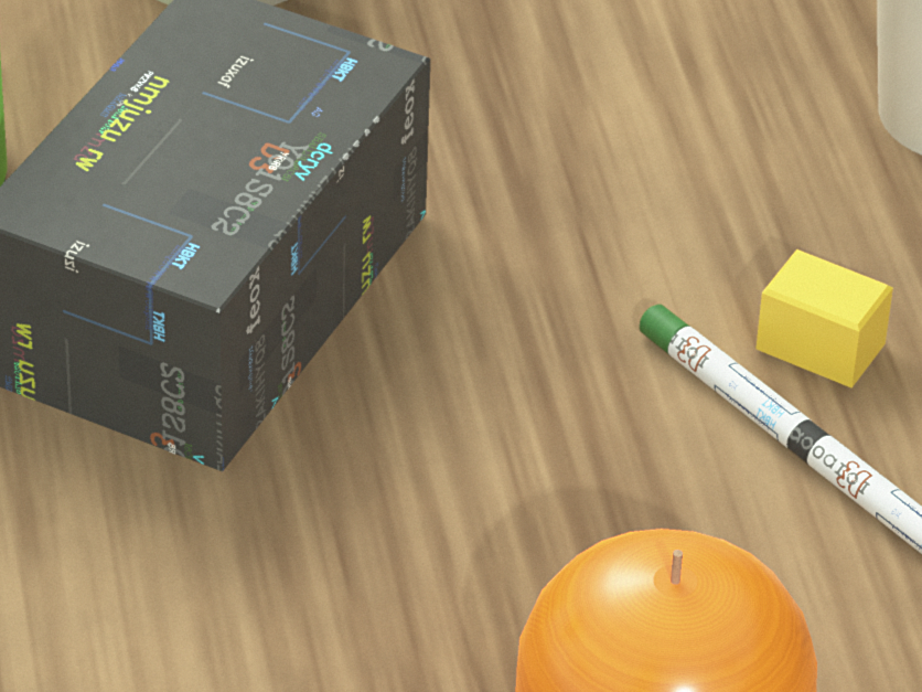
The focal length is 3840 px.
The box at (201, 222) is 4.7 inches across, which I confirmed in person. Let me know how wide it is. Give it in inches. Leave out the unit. 4.7
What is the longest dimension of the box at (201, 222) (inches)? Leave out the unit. 6.7
